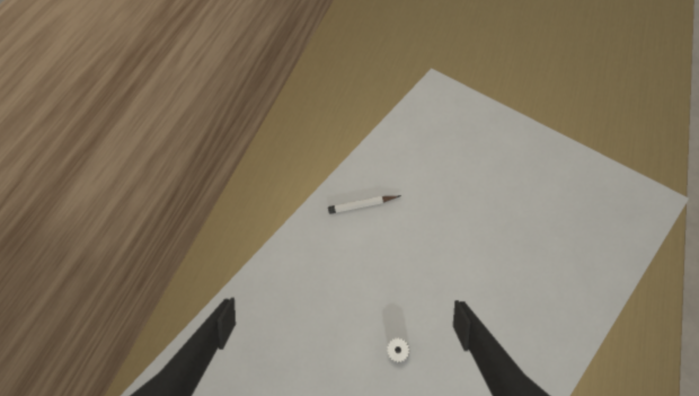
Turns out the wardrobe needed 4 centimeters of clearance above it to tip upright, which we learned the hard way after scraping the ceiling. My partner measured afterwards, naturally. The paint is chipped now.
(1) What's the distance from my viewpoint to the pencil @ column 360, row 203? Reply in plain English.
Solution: Looks like 44.2 centimeters.
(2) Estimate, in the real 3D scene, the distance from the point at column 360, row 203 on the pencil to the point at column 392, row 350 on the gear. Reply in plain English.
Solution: They're about 16.6 centimeters apart.
